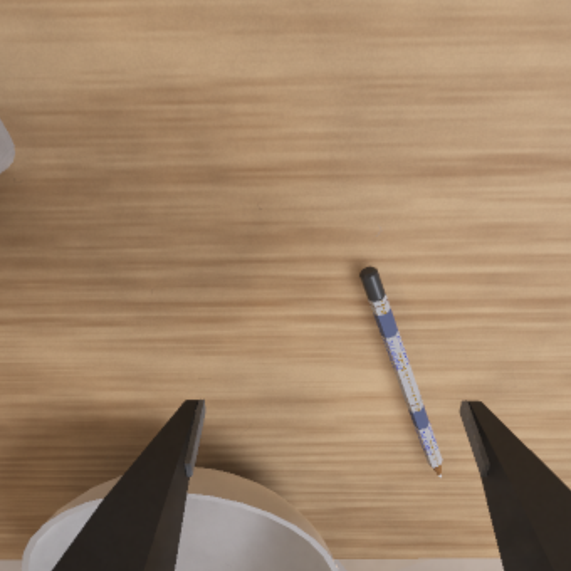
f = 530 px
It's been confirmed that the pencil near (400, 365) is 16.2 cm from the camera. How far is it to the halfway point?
8.1 cm.
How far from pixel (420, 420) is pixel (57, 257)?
Approx. 12.3 cm.
